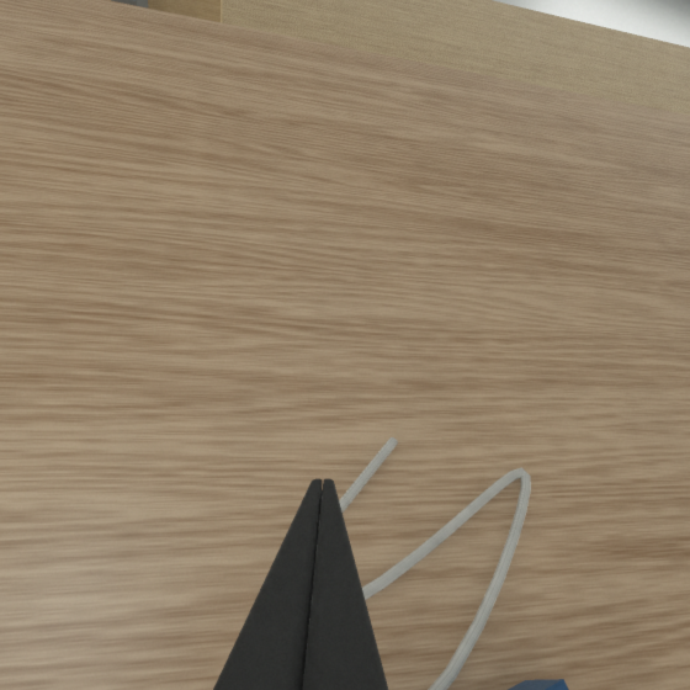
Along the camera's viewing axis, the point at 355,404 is 12.9 inches out.
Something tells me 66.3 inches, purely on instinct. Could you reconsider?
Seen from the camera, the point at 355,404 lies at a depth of 12.9 inches.
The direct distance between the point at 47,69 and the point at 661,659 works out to 28.3 inches.
